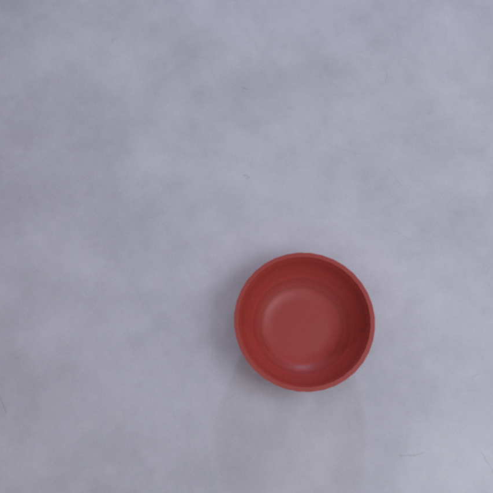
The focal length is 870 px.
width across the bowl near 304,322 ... 9.4cm.
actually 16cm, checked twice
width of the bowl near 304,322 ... 16cm.
